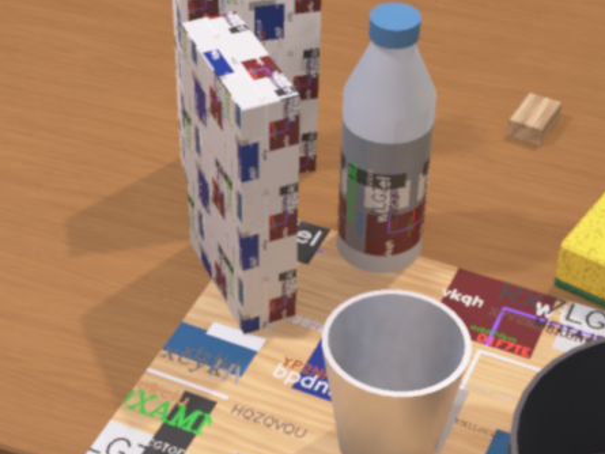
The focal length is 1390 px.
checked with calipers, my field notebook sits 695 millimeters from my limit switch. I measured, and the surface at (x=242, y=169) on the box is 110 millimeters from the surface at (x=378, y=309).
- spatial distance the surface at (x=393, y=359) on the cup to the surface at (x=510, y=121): 284 millimeters
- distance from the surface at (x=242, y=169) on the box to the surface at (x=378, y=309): 110 millimeters
